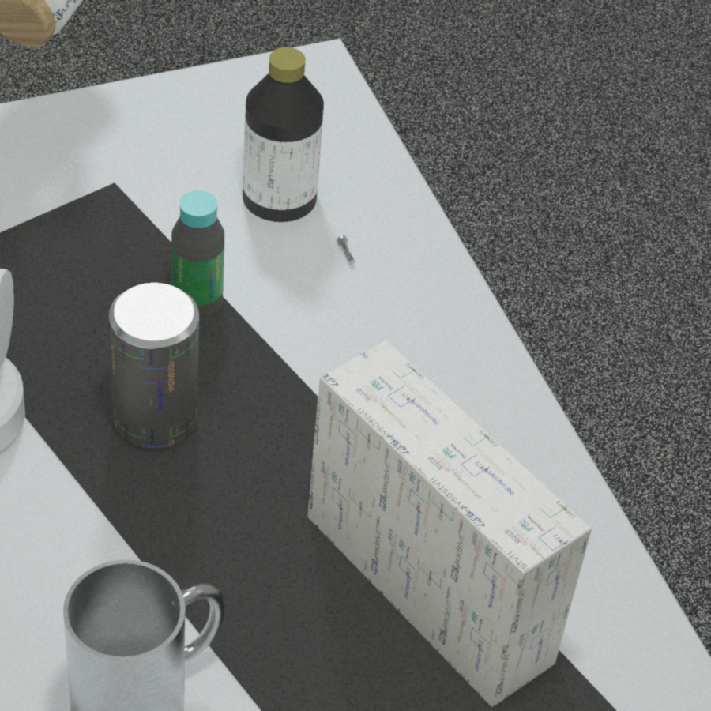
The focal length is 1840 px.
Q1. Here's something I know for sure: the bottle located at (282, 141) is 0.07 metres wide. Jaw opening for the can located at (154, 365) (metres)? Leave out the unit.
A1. 0.07

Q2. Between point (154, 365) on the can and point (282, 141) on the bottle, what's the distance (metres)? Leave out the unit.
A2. 0.31

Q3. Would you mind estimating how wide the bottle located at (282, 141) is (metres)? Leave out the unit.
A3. 0.07

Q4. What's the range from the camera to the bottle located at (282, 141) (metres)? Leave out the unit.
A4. 1.66

